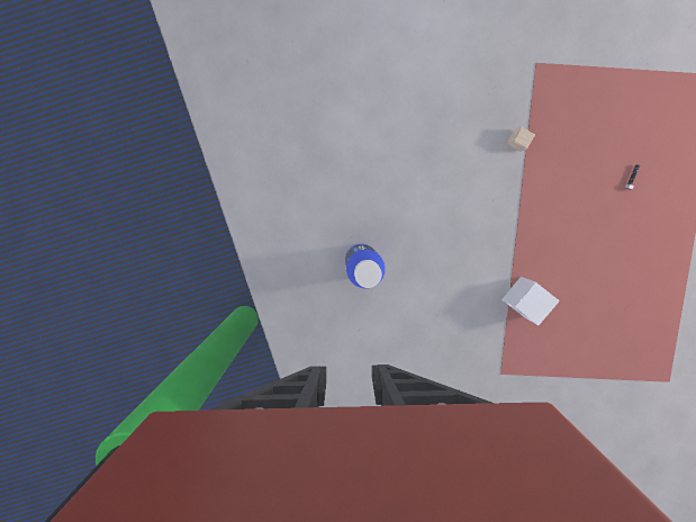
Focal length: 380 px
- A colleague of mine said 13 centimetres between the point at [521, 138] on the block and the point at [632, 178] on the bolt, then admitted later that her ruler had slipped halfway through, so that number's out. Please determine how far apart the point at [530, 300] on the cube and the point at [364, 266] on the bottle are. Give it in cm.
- 24.8 cm
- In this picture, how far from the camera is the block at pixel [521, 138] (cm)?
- 50.9 cm
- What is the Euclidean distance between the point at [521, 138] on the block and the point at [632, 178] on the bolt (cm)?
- 17.3 cm
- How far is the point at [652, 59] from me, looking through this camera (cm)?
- 52.2 cm
